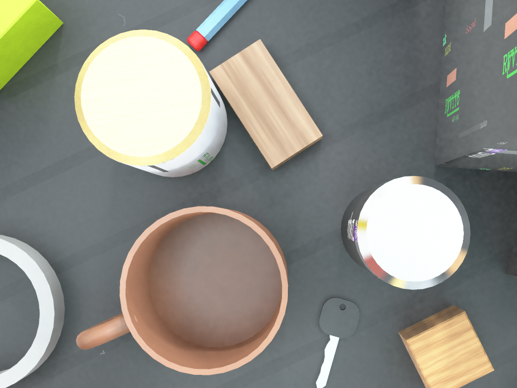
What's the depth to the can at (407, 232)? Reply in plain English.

The can at (407, 232) sits 0.41 meters from the camera.

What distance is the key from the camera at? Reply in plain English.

Seen from the camera, the key lies at a depth of 0.539 meters.

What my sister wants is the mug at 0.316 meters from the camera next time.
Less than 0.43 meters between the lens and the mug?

no

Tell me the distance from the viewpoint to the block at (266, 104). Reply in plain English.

The camera sees the block at (266, 104) at a depth of 0.525 meters.

